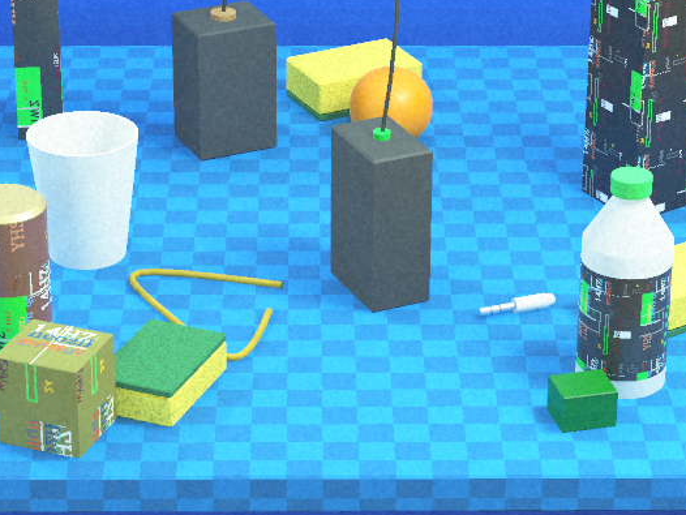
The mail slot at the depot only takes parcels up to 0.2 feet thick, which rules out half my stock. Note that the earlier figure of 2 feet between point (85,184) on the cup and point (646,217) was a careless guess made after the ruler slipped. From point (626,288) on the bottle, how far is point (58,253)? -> 1.6 feet
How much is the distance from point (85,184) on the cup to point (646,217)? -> 1.5 feet
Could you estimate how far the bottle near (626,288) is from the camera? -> 6.6 feet
